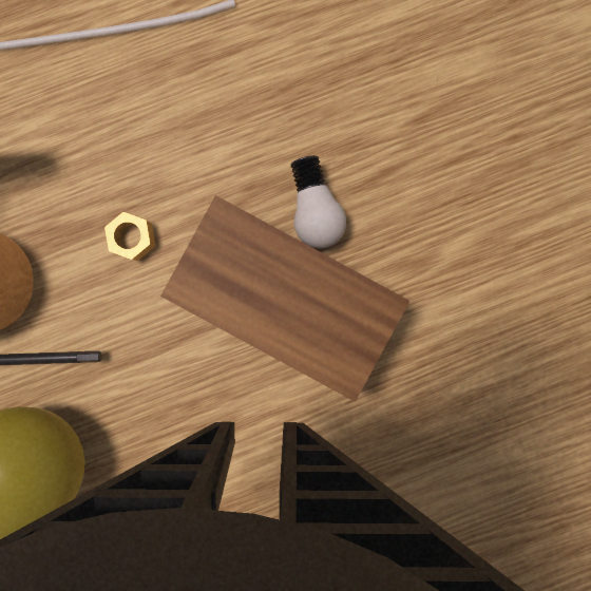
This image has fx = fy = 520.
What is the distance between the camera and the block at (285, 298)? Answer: Approx. 20.6 centimetres
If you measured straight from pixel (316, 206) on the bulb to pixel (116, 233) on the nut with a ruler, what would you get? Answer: Approx. 9.4 centimetres
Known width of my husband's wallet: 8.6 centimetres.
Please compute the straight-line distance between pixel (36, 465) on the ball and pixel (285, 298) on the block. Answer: Approx. 11.7 centimetres
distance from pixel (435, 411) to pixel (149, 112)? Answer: Approx. 19.8 centimetres
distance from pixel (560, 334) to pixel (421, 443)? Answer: Approx. 8.5 centimetres
